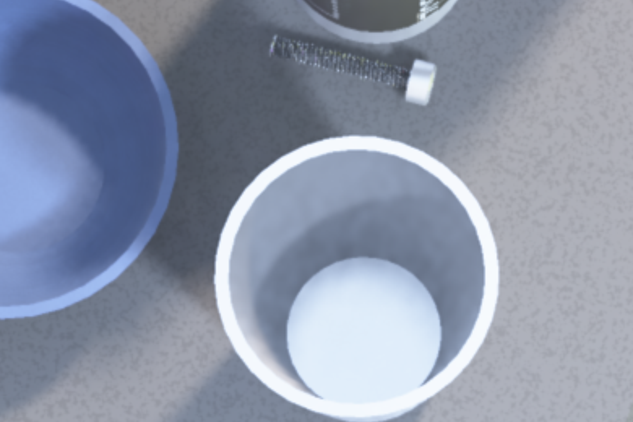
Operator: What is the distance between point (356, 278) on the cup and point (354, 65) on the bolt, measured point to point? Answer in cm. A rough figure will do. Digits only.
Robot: 6
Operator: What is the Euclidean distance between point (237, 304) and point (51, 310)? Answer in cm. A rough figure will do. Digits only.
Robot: 8
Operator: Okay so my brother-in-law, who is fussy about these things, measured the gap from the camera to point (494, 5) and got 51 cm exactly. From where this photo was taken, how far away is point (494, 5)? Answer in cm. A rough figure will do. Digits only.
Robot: 51
